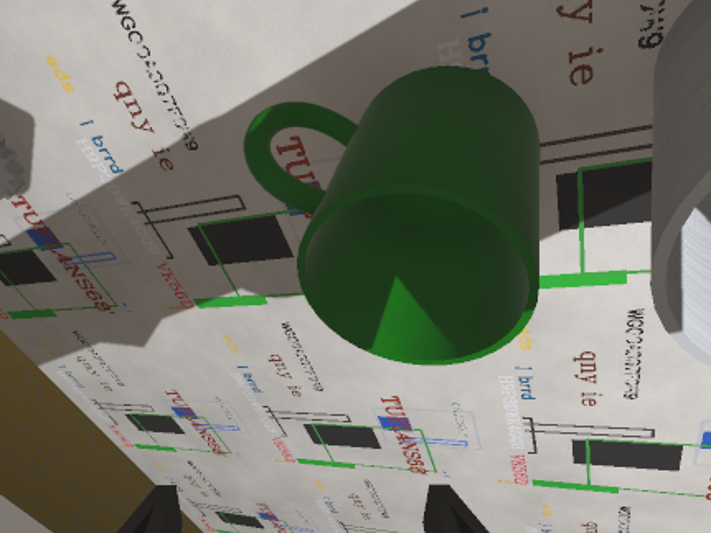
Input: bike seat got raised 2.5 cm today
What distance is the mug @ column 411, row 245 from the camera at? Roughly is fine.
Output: 26 cm
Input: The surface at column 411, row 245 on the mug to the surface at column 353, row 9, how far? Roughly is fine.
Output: 10 cm
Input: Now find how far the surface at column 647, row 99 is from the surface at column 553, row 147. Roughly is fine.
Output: 4 cm
